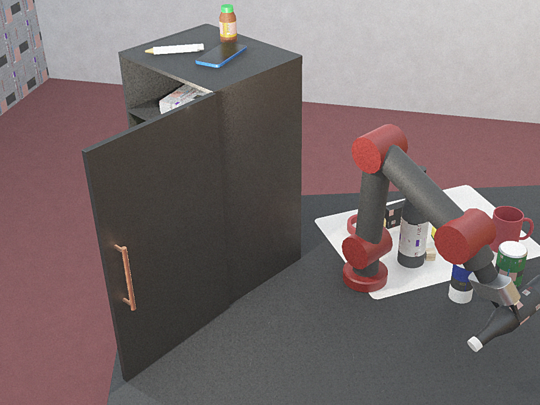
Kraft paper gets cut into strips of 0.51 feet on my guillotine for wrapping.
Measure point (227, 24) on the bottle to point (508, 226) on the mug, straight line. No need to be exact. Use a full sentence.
Measured point to point, point (227, 24) on the bottle and point (508, 226) on the mug are 3 feet apart.
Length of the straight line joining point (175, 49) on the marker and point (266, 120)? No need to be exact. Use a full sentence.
The vector from point (175, 49) on the marker to point (266, 120) has a length of 1 foot.
